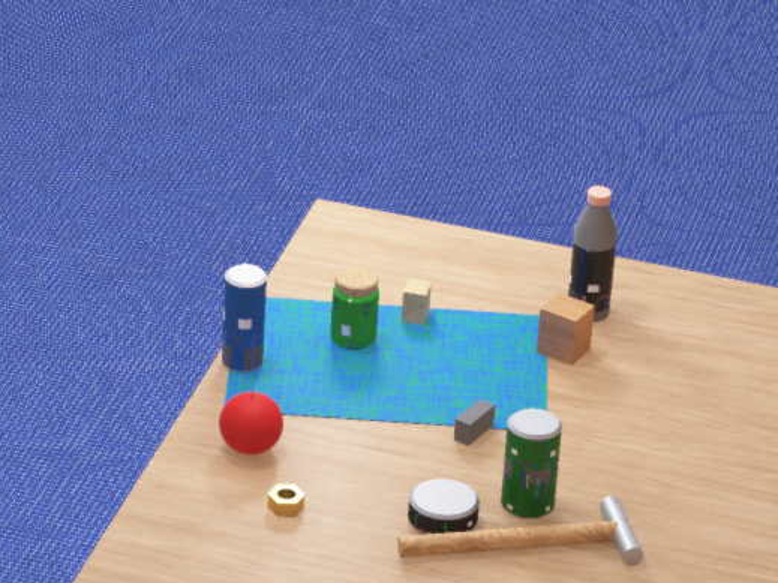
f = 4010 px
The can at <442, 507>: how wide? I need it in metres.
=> 0.08 metres
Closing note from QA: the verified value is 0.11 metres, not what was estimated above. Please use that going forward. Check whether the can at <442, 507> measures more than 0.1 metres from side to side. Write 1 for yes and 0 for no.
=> 1
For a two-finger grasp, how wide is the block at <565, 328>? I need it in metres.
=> 0.09 metres
